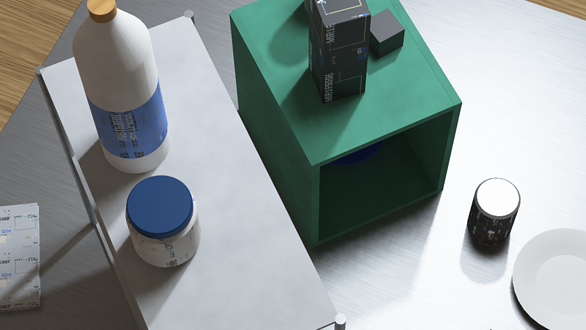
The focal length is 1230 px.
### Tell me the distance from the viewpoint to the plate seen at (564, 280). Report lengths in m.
2.01 m.

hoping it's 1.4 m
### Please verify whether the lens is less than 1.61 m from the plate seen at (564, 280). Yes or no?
No.

